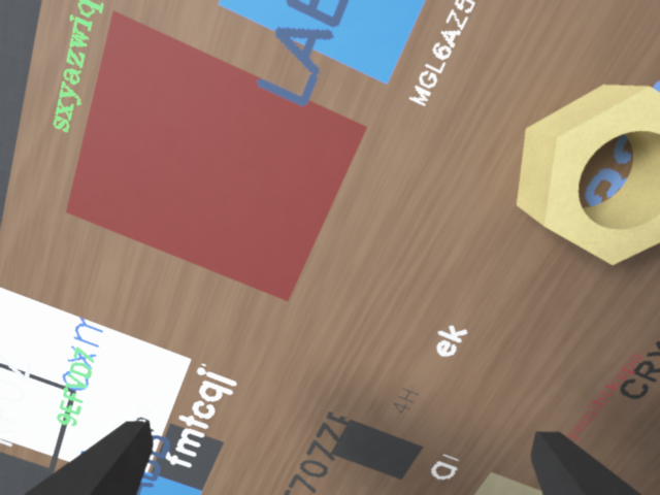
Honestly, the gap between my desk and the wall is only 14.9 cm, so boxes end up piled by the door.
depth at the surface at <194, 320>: 15.3 cm
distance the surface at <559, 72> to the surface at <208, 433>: 16.5 cm
